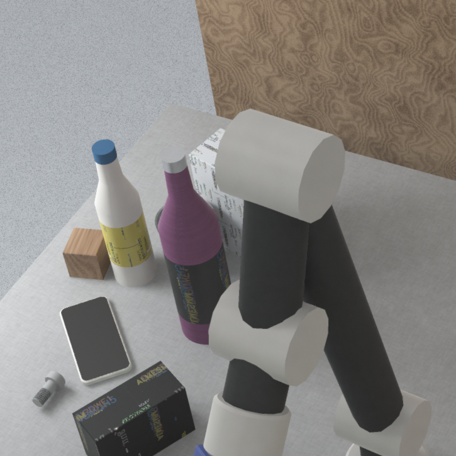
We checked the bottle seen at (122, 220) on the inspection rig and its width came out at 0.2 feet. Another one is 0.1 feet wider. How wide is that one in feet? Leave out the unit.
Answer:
0.3
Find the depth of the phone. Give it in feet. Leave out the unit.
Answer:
6.7
